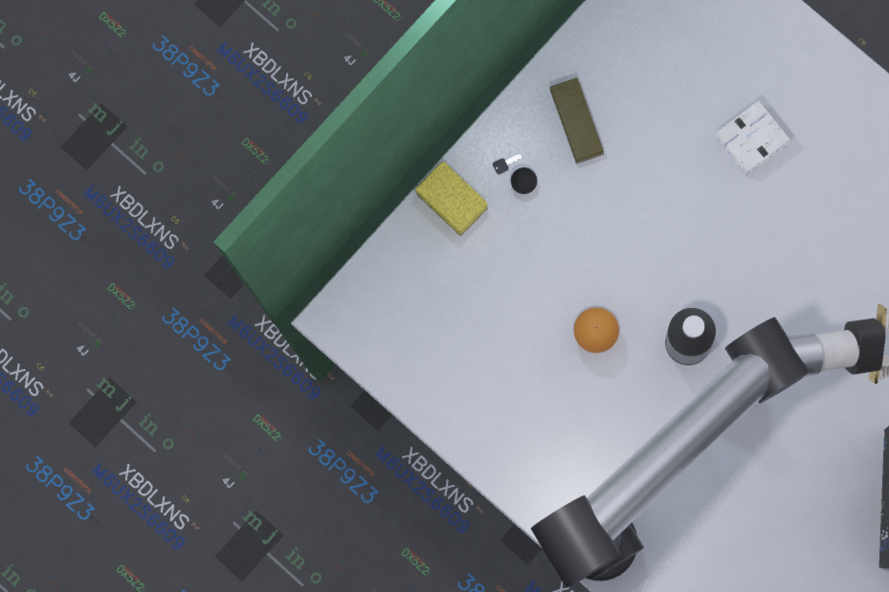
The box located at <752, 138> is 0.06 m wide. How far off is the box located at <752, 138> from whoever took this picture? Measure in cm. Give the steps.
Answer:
Actual size ~ 6.0 cm, as given
Edge pixels: (730, 155), (774, 121)
Size in the image = sqrt((774 - 730)**2 + (155 - 121)**2) = 56 px
Focal length ~ 2690 px
Distance = focal length * actual size / size in the image = 2690 * 6.0 / 56 = 288.2 cm
